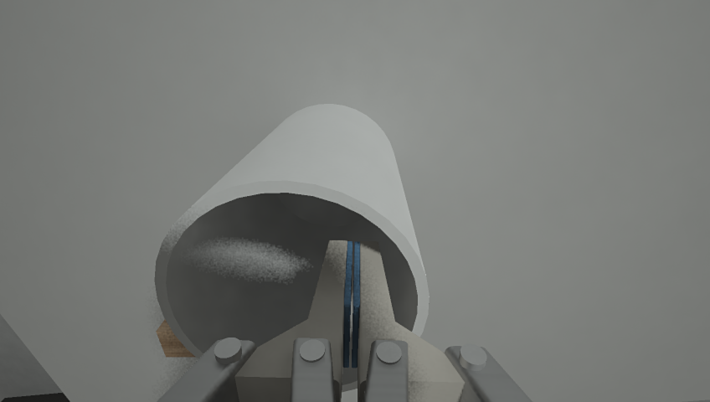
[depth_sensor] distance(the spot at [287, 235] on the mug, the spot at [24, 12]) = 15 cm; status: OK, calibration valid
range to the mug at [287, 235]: 16.1 cm
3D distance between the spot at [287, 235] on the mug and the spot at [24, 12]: 15 cm
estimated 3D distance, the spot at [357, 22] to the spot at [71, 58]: 13.2 cm
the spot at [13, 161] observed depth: 17.5 cm
